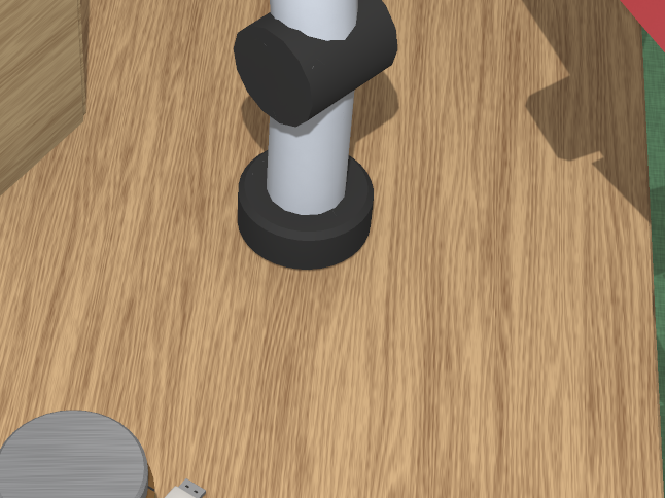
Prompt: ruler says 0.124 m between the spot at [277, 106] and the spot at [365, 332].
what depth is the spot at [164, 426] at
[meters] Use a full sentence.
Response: The camera sees the spot at [164, 426] at a depth of 0.893 m.

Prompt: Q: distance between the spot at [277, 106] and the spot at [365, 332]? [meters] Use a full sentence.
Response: Measured point to point, the spot at [277, 106] and the spot at [365, 332] are 0.124 m apart.

